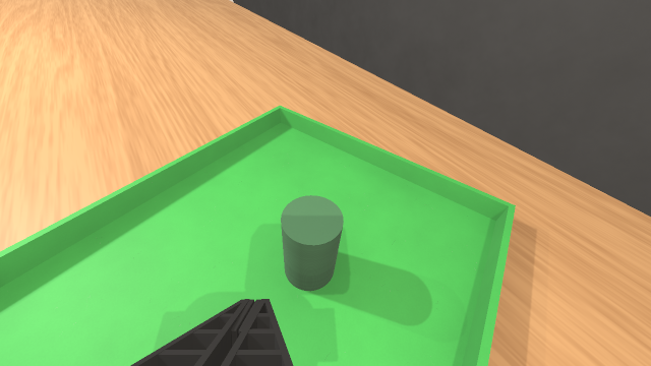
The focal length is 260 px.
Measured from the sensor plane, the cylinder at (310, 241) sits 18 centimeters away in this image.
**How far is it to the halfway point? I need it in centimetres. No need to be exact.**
9

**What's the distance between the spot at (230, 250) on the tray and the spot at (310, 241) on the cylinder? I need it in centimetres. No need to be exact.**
11

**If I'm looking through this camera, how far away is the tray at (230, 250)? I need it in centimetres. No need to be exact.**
25

